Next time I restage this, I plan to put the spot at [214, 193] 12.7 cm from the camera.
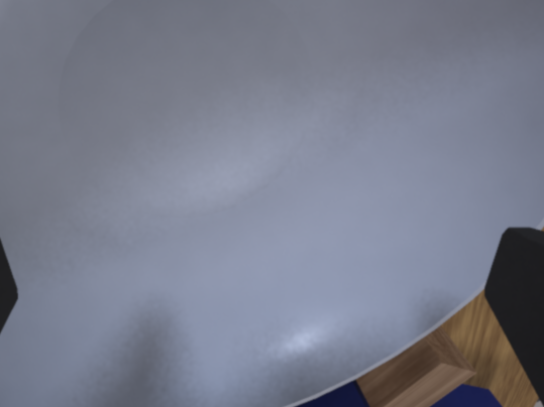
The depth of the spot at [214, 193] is 14.8 cm.
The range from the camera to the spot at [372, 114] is 14.4 cm.
